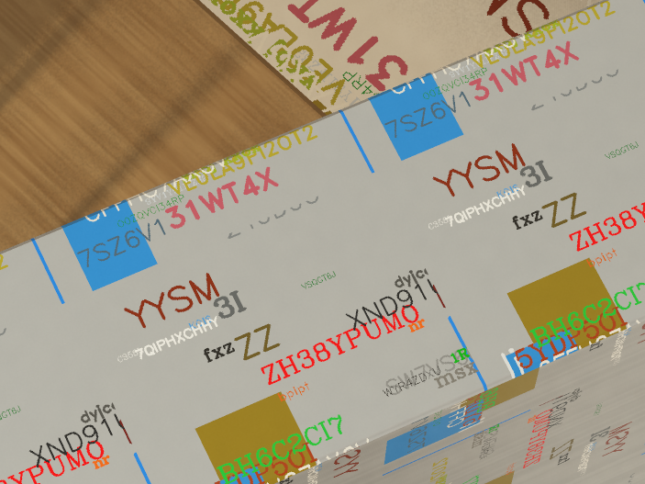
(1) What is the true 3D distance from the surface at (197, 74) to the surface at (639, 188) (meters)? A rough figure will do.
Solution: 0.34
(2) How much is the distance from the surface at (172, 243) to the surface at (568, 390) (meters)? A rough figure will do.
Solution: 0.07
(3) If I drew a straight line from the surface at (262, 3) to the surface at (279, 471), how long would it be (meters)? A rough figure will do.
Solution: 1.24
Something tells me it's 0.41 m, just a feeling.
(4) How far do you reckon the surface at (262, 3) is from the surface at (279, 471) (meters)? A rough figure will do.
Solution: 1.24
